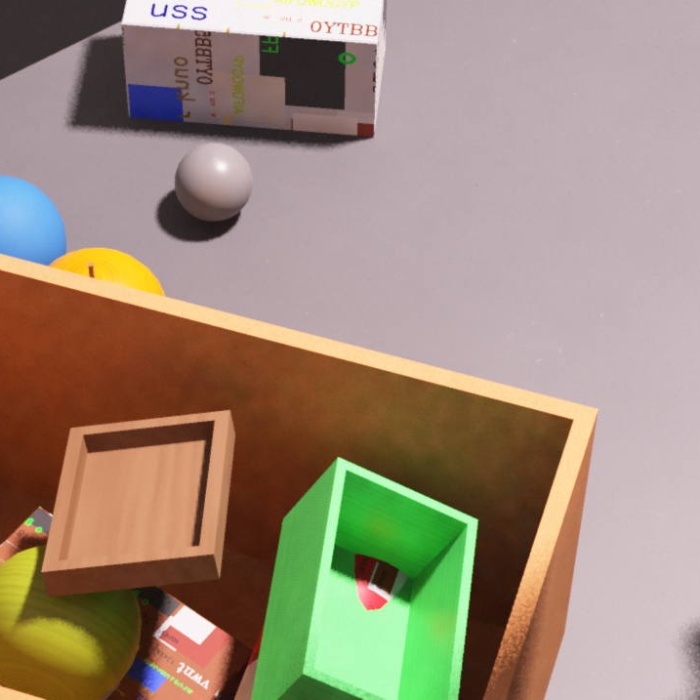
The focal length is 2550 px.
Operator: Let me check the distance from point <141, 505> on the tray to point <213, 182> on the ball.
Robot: approximately 28.4cm
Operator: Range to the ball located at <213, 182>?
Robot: approximately 127.4cm
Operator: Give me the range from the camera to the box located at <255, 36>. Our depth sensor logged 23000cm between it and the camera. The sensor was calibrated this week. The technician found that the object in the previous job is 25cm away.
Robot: I think there's been a mix-up: it looks like 129.1cm, not 23000cm.
